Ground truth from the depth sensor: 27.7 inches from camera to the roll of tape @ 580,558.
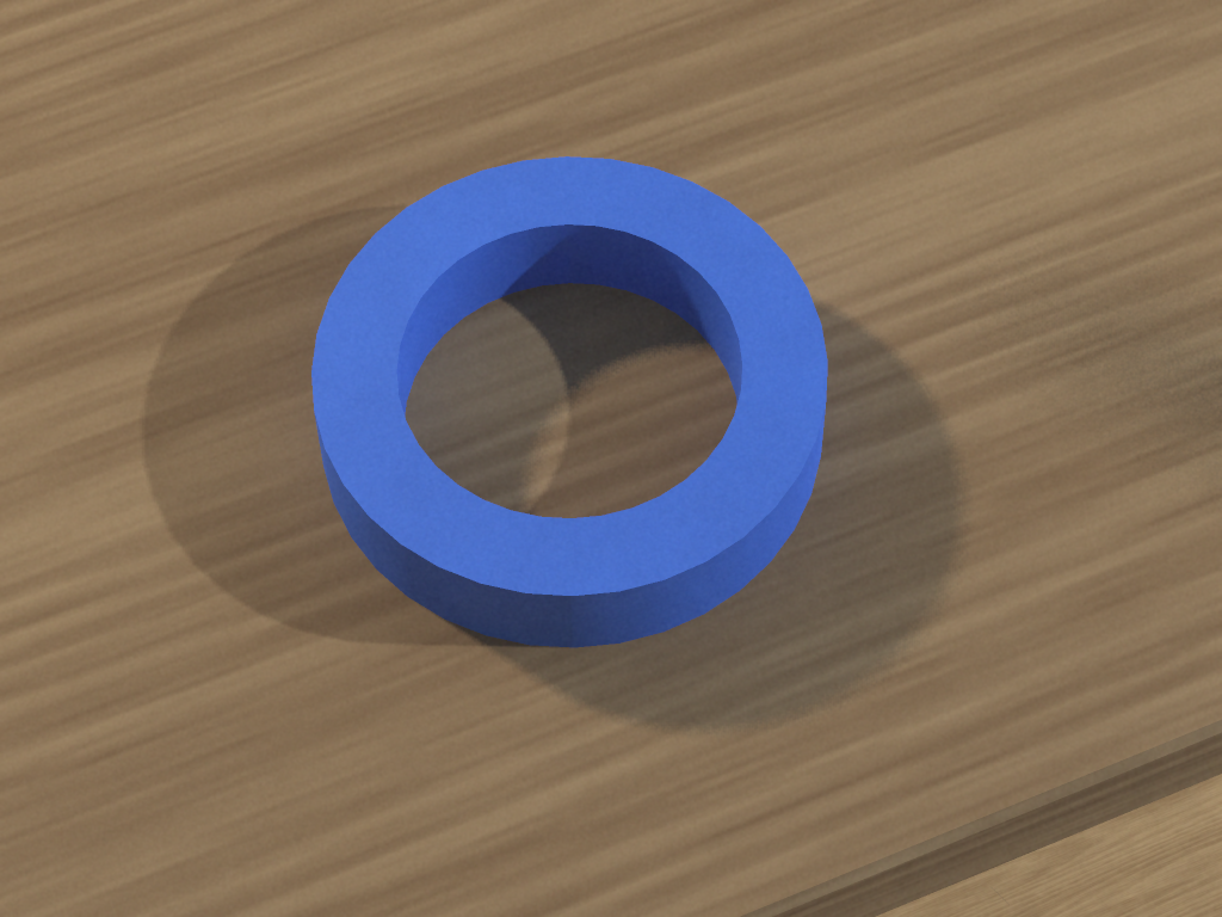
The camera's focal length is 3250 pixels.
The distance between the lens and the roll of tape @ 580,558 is 27.7 inches.
